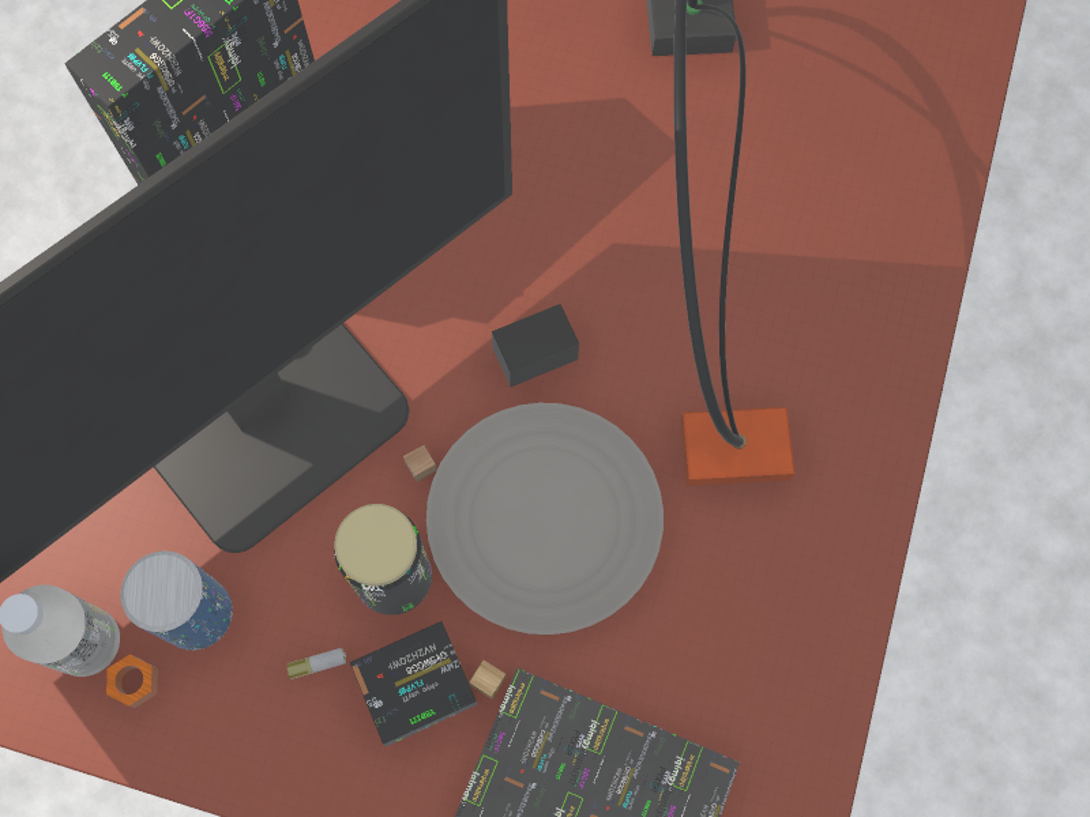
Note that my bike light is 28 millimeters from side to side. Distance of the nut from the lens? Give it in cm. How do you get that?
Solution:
True span ≈ 4.8 cm
Endpoints: (108, 669), (157, 694)
Apparent span = sqrt((157 - 108)^2 + (694 - 669)^2) = 55 px
Focal length ≈ 1320 px
Depth = focal length * true span / apparent span = 1320 * 4.8 / 55 = 115.2 cm
